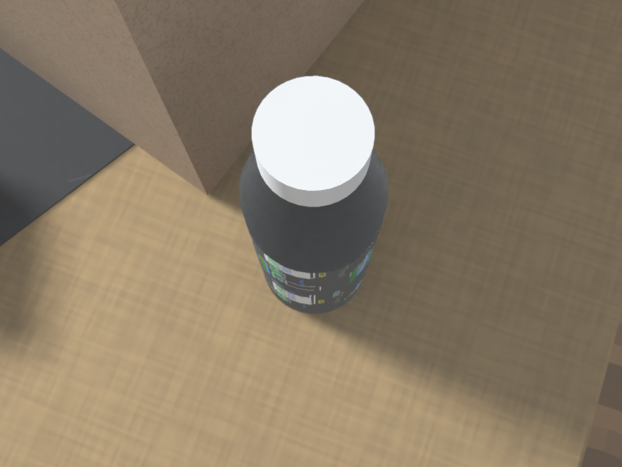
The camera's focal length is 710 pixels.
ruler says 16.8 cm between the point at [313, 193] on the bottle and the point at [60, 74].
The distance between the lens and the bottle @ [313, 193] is 16.5 cm.
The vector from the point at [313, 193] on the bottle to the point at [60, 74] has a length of 16.8 cm.
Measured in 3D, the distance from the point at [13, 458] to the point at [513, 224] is 22.6 cm.
